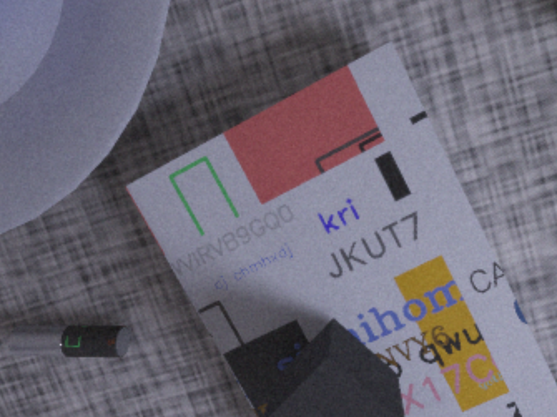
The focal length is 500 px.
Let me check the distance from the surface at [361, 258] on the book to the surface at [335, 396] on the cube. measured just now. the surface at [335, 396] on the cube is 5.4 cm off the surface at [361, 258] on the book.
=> 5.4 cm
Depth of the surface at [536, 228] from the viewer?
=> 20.3 cm
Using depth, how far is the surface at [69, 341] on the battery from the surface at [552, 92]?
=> 23.3 cm
